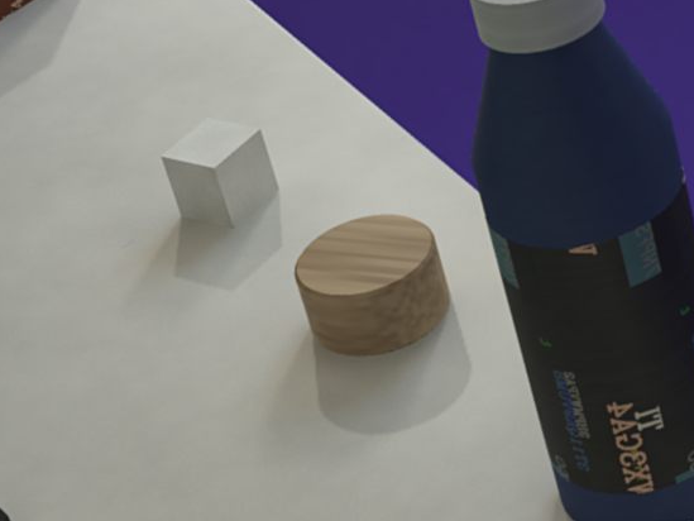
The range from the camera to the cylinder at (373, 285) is 31 inches.
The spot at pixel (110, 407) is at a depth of 32 inches.
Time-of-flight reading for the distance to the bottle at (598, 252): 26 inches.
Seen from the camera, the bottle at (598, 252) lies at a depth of 26 inches.
